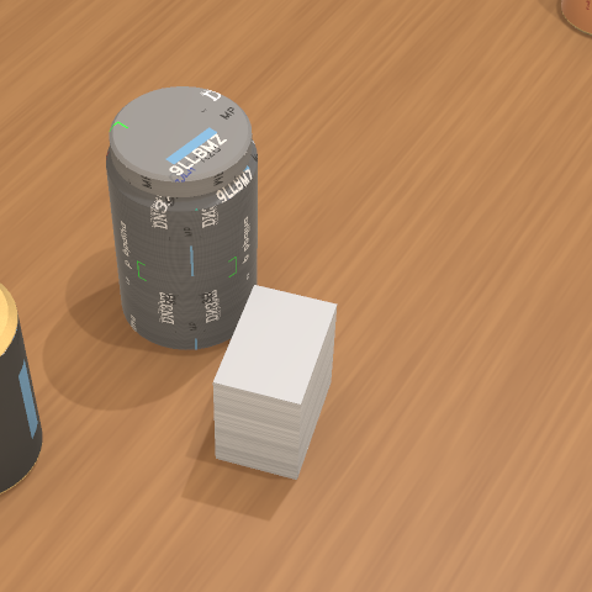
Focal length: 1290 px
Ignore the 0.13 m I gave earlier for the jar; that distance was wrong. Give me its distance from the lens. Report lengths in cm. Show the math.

True size ≈ 7.8 cm
Edges: (112, 218), (257, 218)
Size in the image = 257 - 112 = 145 px
Distance from the camera = focal length · true size / size in the image = 1290 · 7.8 / 145 = 69.4 cm
